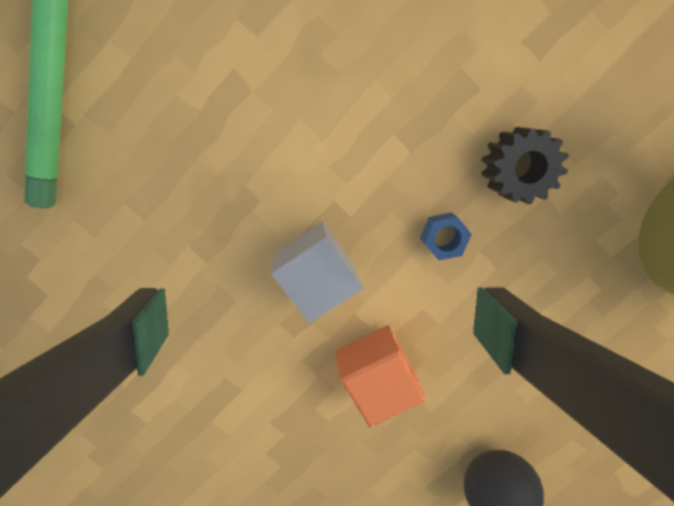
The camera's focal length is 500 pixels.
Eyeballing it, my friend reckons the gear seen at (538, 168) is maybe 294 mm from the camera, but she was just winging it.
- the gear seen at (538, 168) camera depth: 232 mm.
